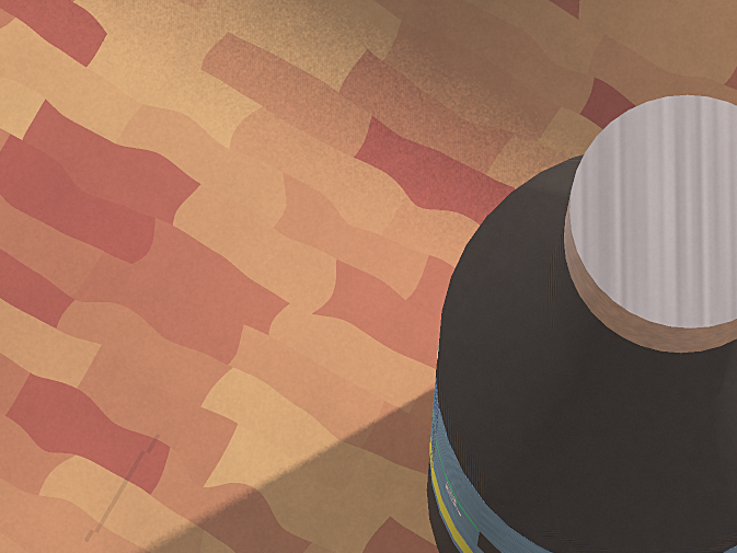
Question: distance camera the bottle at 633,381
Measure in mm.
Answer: Maybe 609 mm.

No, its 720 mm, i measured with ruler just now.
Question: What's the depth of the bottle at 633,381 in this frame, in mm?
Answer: 720 mm from the camera.

